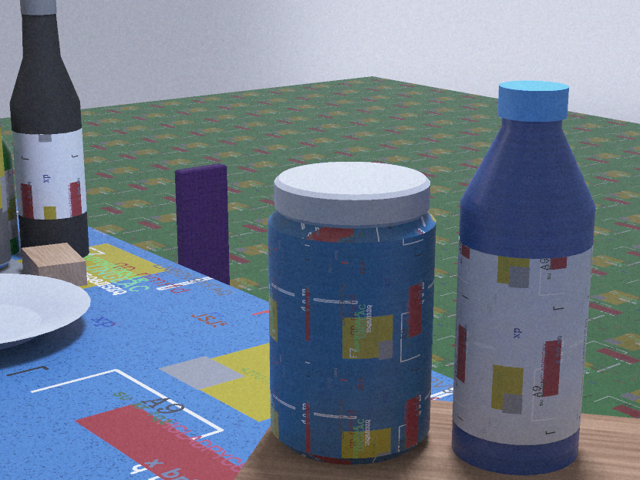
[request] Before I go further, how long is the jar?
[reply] Approximately 14 centimetres
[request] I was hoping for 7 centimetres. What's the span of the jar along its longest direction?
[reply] Approximately 14 centimetres
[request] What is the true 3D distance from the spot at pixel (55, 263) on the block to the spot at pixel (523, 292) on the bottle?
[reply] Approximately 59 centimetres
